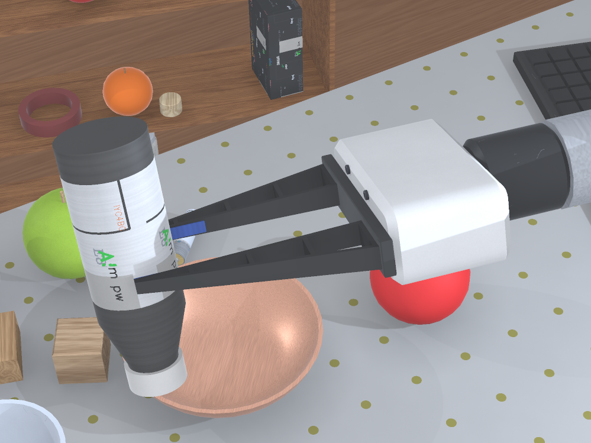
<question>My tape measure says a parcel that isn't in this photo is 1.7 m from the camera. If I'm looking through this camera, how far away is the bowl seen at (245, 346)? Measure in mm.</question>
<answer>830 millimeters.</answer>
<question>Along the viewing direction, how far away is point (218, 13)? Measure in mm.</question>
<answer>2566 millimeters.</answer>
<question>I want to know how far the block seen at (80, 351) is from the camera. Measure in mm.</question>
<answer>790 millimeters.</answer>
